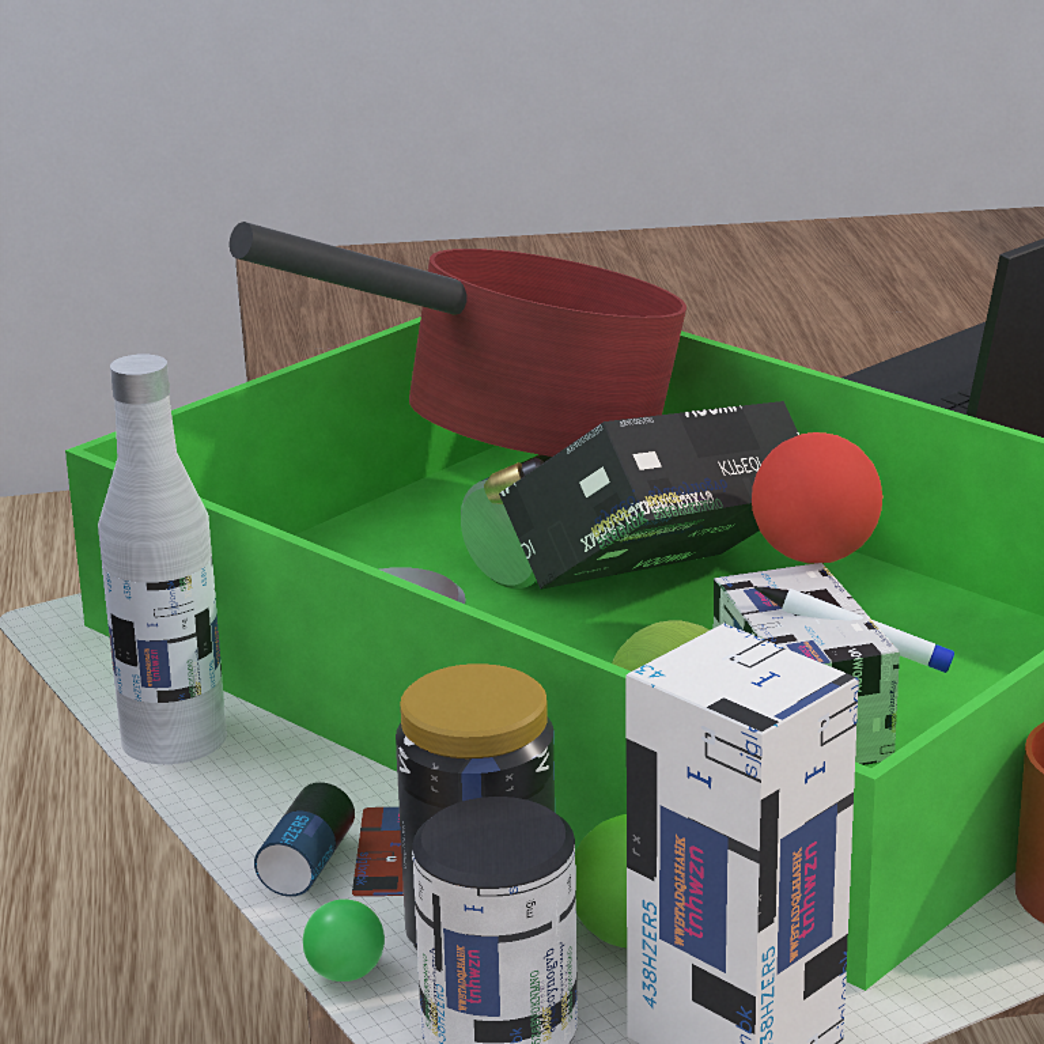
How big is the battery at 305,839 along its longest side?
67 mm

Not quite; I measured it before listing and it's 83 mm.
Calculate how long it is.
83 mm

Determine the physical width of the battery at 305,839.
39 mm

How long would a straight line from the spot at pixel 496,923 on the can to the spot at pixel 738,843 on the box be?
148 mm

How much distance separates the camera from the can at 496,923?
1363 mm

